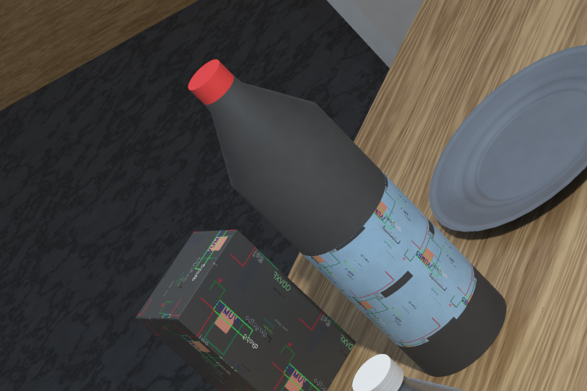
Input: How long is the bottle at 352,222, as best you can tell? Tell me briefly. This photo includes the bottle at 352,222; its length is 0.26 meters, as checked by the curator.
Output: 0.26 meters end to end.
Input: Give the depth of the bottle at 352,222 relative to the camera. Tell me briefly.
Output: 1.03 meters.
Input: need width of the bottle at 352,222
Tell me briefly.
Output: 0.07 meters wide.
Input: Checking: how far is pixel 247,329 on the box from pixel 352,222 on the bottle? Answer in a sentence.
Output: I get 0.16 meters.
